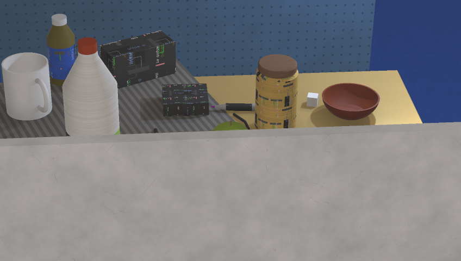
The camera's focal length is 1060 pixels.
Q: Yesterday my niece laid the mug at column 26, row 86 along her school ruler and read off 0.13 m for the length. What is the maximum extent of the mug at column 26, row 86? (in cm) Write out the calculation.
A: Physical span = 13.0 cm (your figure)
So the length is 13.0 cm.
